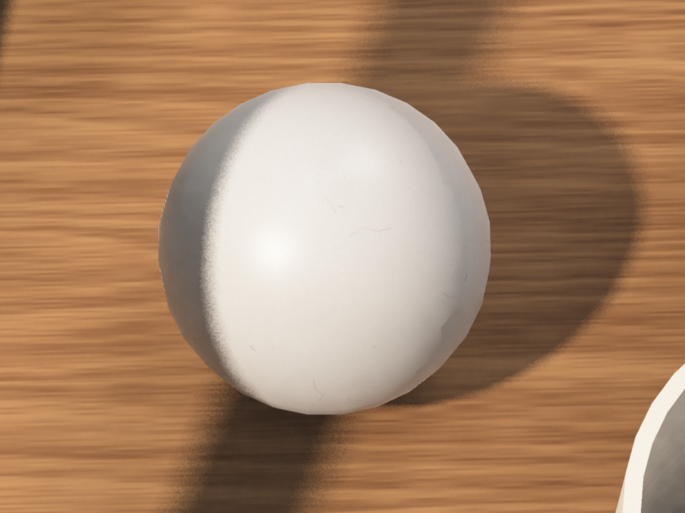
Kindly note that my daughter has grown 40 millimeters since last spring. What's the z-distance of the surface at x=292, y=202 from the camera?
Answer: It's 562 millimeters away.
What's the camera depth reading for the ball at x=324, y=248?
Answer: I'd say 560 millimeters.
